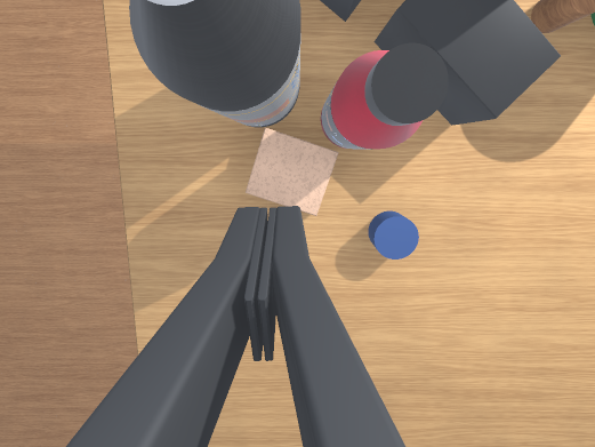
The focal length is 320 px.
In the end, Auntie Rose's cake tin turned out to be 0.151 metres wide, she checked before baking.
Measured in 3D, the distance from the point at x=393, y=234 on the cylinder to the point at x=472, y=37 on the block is 0.146 metres.
